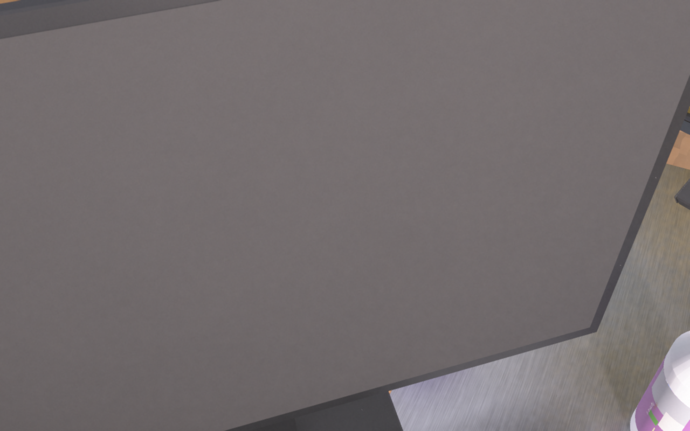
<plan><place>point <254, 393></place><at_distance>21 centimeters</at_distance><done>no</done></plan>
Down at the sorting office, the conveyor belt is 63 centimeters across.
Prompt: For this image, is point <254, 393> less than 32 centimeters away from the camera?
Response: no

